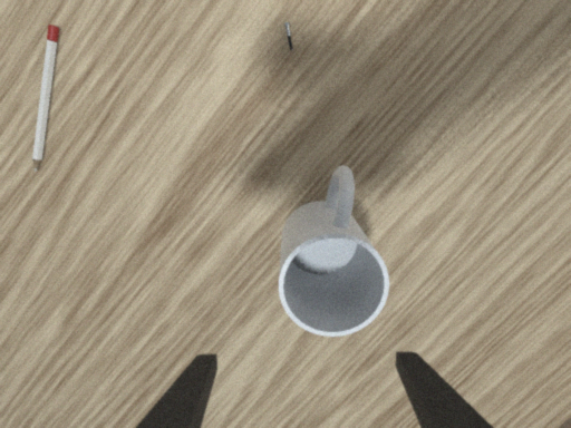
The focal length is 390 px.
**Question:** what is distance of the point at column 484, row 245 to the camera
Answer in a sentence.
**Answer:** The range from the camera to the point at column 484, row 245 is 0.343 m.

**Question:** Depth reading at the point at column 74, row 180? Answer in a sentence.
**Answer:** The range from the camera to the point at column 74, row 180 is 0.333 m.

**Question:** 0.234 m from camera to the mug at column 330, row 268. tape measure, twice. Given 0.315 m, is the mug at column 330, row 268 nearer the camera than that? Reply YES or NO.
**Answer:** YES

